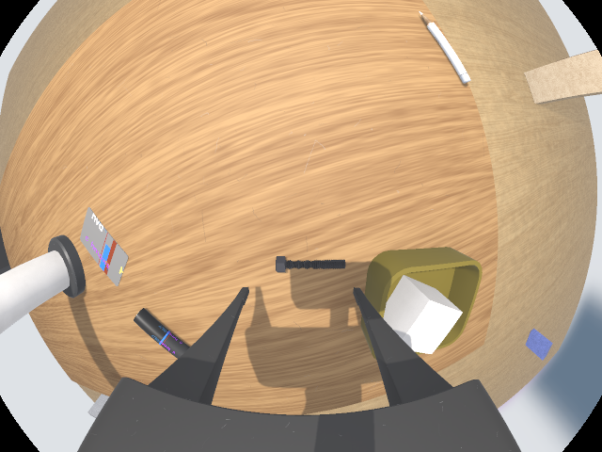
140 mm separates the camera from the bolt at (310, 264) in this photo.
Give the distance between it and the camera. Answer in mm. 140 mm
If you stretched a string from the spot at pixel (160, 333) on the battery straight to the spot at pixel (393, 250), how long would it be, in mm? 209 mm
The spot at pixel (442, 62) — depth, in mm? 115 mm
